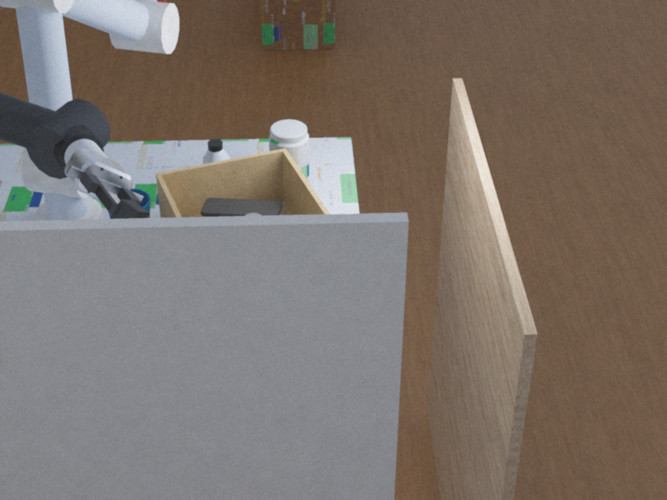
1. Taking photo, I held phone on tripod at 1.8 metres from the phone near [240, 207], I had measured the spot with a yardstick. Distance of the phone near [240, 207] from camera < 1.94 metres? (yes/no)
yes
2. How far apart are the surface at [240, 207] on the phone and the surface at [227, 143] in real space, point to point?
~0.32 metres
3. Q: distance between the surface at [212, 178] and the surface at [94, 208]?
~0.21 metres
